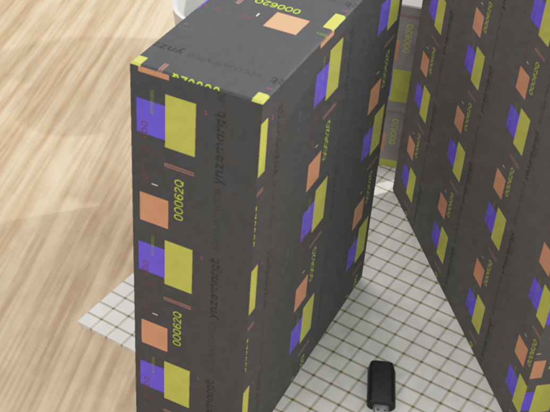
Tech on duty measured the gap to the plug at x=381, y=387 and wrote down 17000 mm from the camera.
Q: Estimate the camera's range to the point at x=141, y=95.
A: I'd say 453 mm.
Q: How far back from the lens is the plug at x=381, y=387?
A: About 593 mm, going by the photo. Is 17000 mm a typo?
